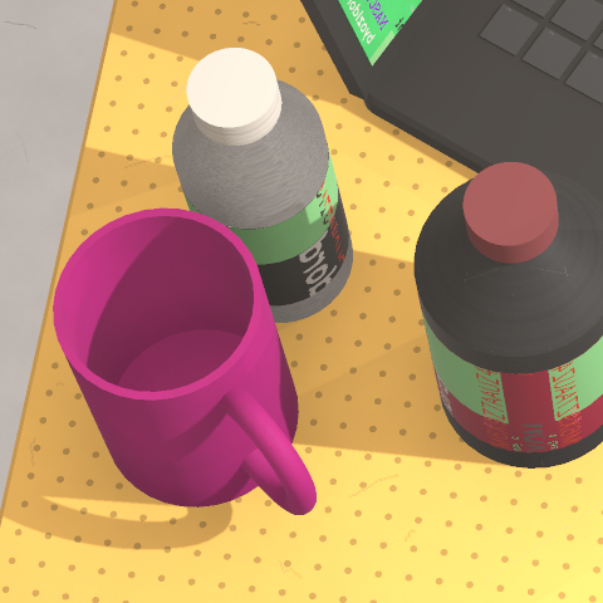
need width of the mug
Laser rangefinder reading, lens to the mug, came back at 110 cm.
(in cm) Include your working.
Depth = 110.0 cm (as stated)
Edges: (88, 404), (280, 344)
Span in pixels = sqrt((280 - 88)**2 + (404 - 344)**2) = 201 px
Focal length ~ 3350 px
True span = depth * span in pixels / focal length = 110.0 * 201 / 3350 = 6.6 cm
